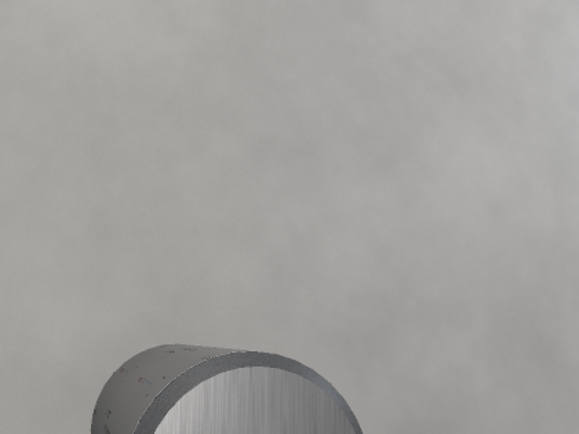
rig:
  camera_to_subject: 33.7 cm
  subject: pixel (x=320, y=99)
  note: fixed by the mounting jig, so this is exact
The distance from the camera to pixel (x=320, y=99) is 33.7 cm.
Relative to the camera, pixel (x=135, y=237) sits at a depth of 27.8 cm.
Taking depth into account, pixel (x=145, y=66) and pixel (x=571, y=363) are 30.3 cm apart.
